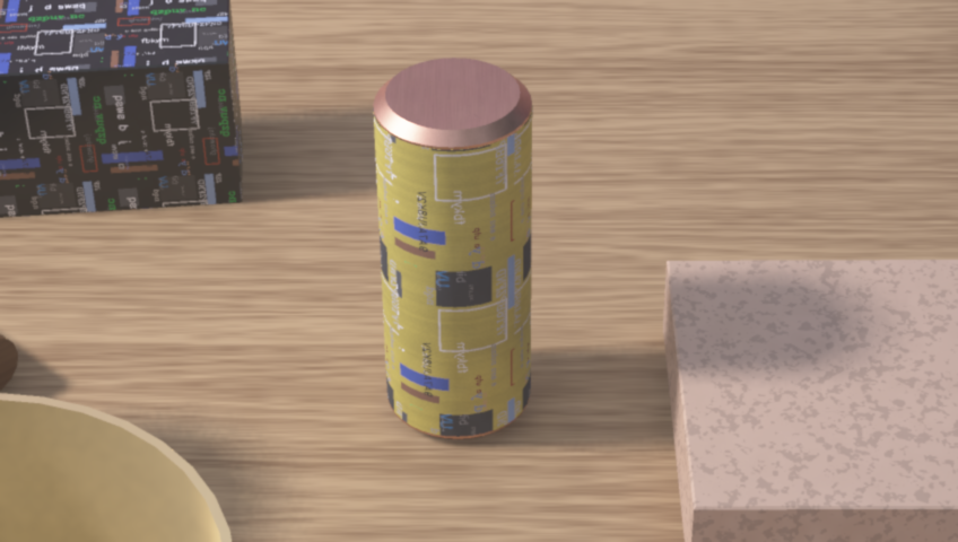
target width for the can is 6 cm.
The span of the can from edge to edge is 5 cm.
